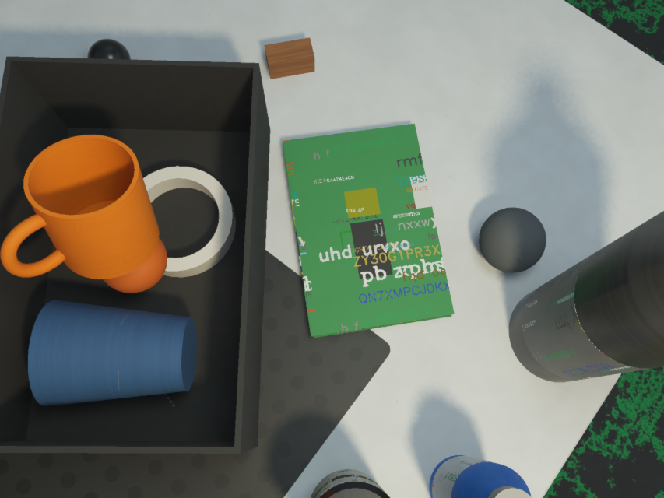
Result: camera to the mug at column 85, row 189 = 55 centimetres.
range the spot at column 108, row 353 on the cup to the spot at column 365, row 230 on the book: 26.9 centimetres
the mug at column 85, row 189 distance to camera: 55 centimetres
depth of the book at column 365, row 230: 63.9 centimetres
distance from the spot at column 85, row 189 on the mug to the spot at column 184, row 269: 11.7 centimetres
